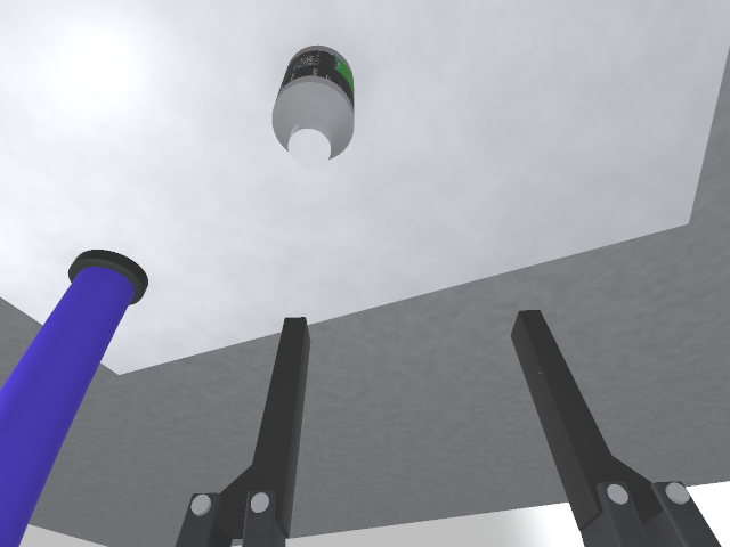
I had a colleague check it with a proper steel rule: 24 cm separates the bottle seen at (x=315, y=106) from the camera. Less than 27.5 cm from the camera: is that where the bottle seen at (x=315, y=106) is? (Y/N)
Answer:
Y
